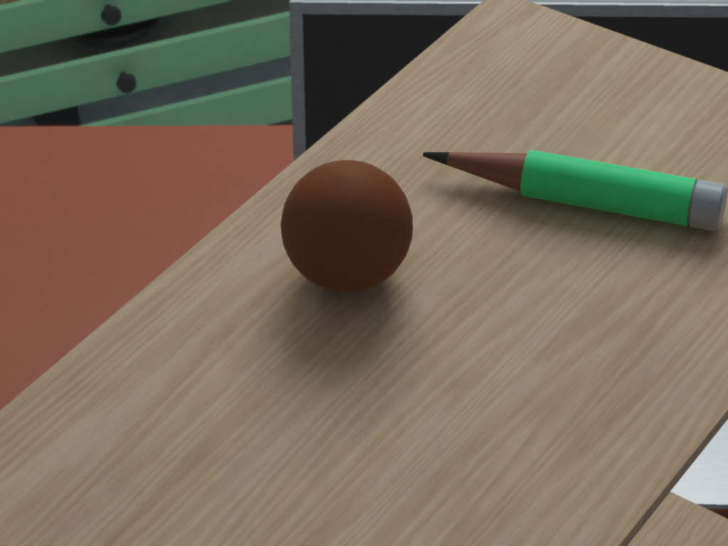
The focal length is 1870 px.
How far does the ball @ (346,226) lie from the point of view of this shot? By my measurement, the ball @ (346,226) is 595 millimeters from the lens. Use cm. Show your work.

Depth ≈ 59.5 cm (given)
Answer: 59.5 cm
